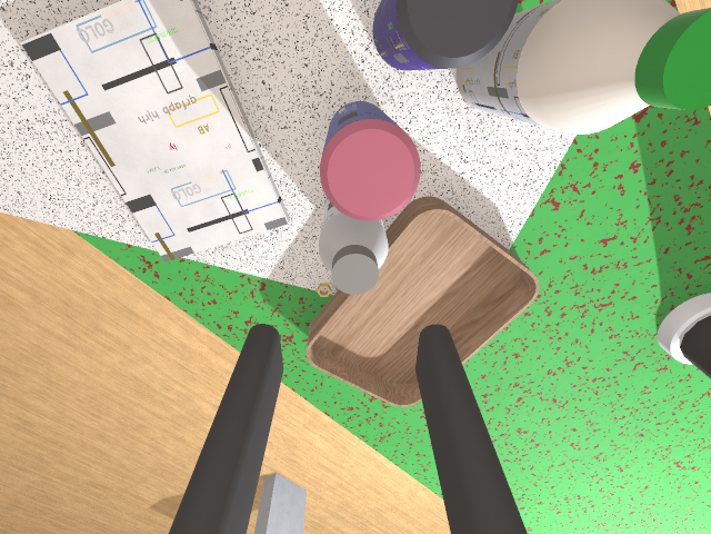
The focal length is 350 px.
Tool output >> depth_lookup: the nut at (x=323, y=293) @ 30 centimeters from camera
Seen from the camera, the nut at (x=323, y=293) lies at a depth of 30 centimeters.
